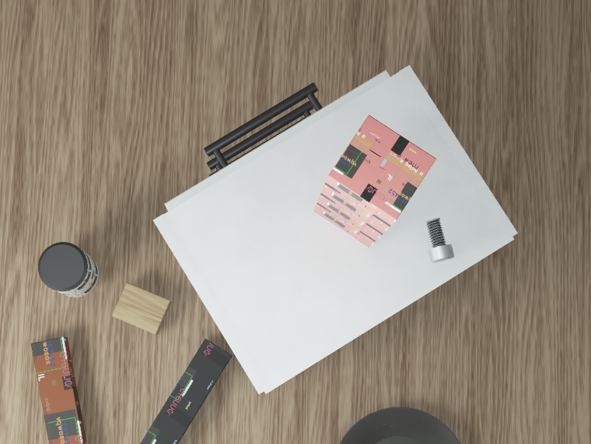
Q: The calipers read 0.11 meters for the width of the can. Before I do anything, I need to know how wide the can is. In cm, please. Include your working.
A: True span ≈ 11.0 cm (from the question)
Answer: 11.0 cm
